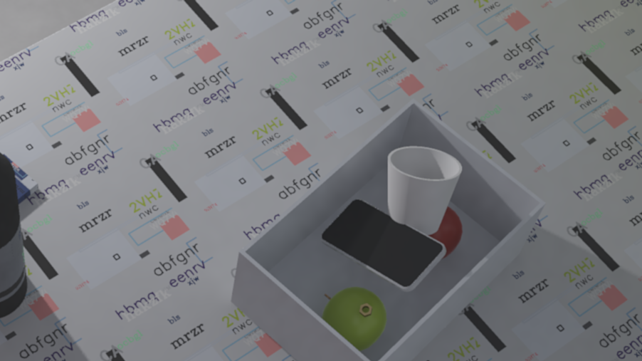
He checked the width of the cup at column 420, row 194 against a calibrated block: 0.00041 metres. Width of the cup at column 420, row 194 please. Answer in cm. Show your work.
0.00041 metres can't be right, so I'll go by the picture.
Depth ≈ 157.0 cm
Edge pixels: (387, 174), (449, 199)
Span in the image = √((449 − 387)² + (199 − 174)²) = 67 px
Focal length ≈ 1400 px
True span = depth × span in the image / focal length = 157.0 × 67 / 1400 = 7.5 cm
